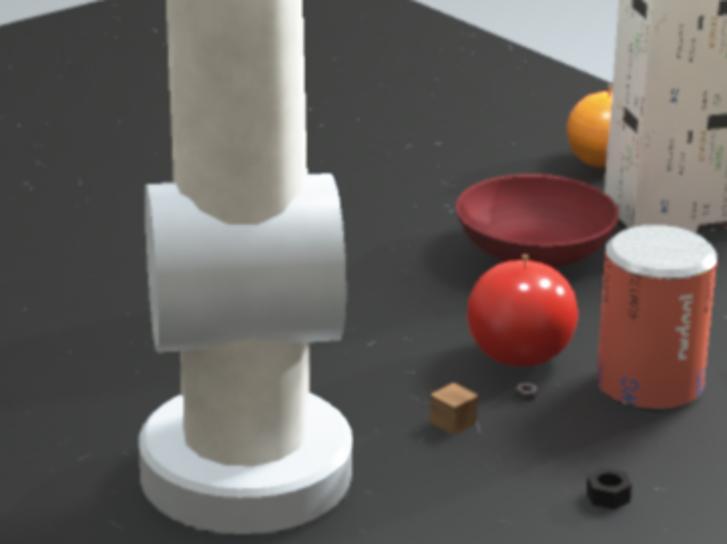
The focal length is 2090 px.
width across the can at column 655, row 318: 0.07 m
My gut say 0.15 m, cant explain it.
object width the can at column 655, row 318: 0.07 m
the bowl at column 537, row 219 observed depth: 1.69 m
